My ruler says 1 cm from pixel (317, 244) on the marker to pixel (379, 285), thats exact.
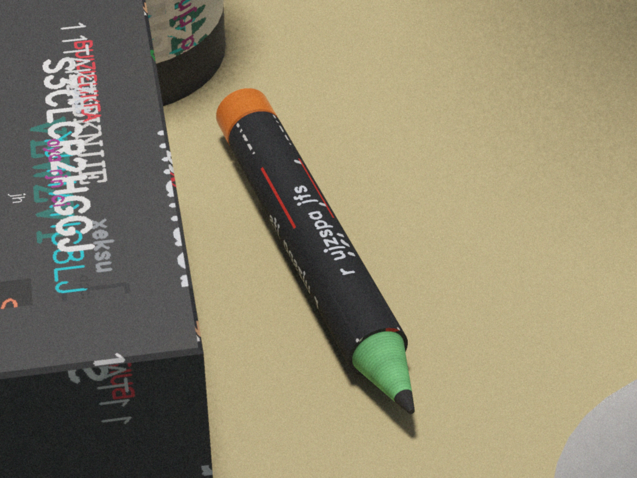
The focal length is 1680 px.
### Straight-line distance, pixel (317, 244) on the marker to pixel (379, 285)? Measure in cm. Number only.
1

